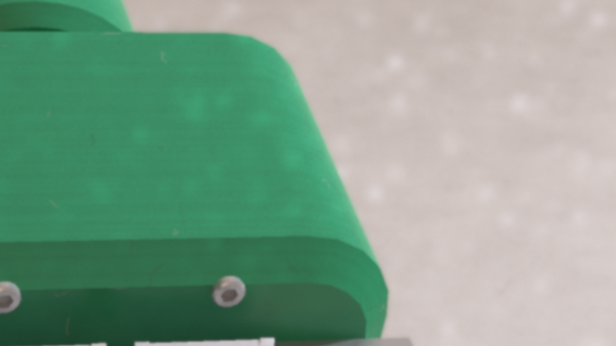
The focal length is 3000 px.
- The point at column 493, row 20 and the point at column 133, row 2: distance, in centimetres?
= 21.5
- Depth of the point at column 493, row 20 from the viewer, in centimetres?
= 174.2
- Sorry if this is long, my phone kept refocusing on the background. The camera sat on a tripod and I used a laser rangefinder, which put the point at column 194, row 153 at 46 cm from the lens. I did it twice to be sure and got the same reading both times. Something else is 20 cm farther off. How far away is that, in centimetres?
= 66
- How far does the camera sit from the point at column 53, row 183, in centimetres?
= 44.7
